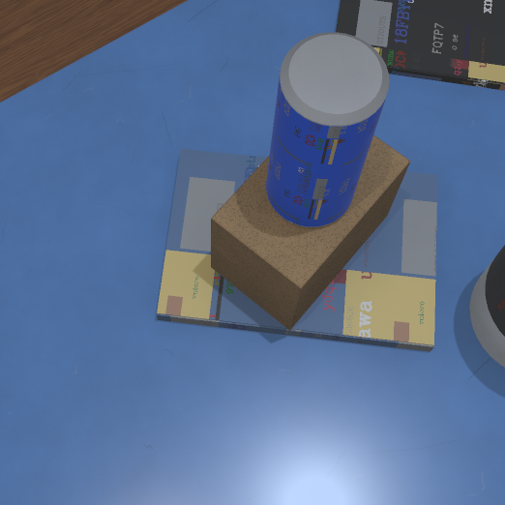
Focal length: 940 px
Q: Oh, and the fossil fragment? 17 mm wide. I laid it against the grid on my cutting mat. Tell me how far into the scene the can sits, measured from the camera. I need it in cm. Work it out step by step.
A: Actual span ~ 5.1 cm
Endpoints: (275, 113), (370, 145)
Span in pixels = sqrt((370 - 275)**2 + (145 - 113)**2) = 100 px
Depth = focal length * actual span / span in pixels = 940 * 5.1 / 100 = 47.9 cm
